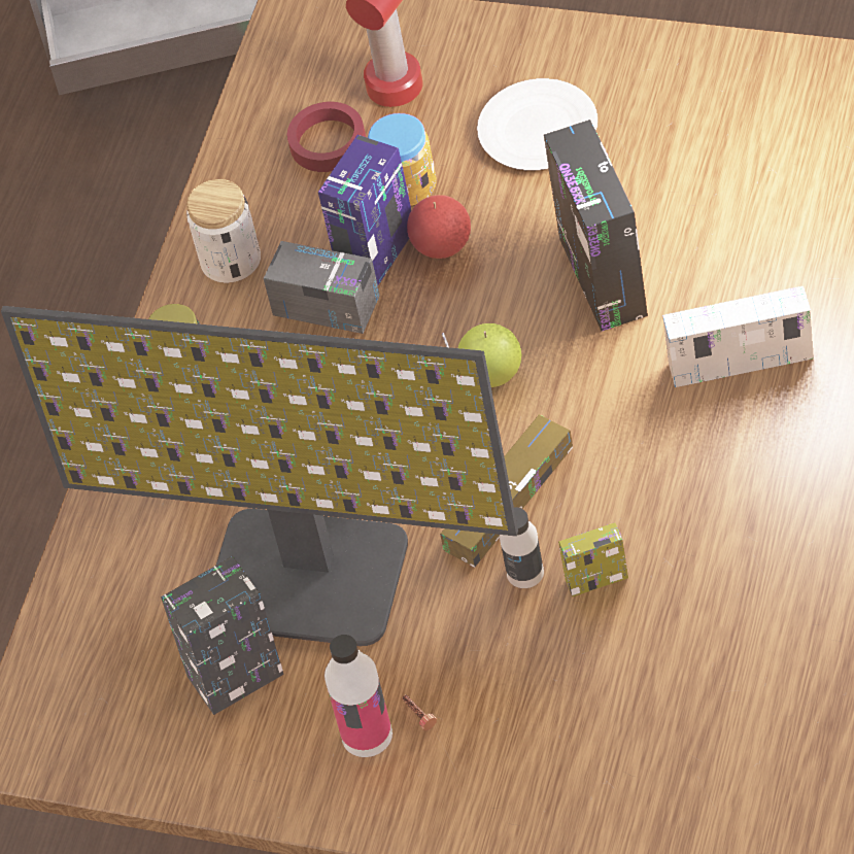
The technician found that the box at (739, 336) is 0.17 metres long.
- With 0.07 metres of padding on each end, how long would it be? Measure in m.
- 0.31 metres
